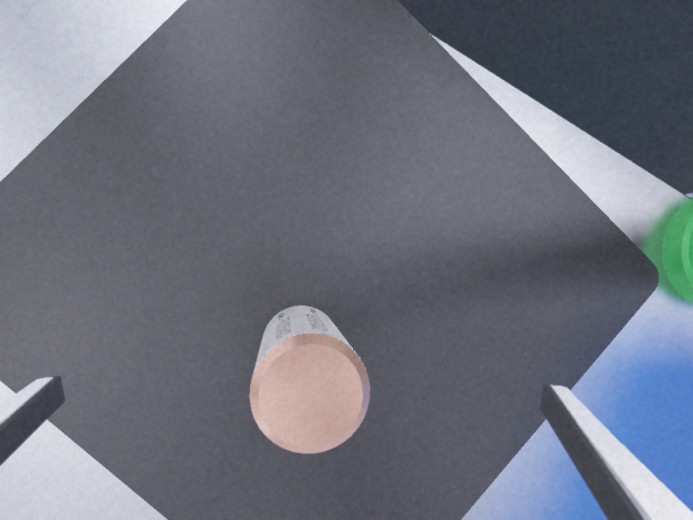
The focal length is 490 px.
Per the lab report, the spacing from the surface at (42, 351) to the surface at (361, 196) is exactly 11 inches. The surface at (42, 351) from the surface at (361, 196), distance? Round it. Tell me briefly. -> 11 inches
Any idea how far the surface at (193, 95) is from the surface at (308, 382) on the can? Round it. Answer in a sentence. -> It comes to 10 inches.
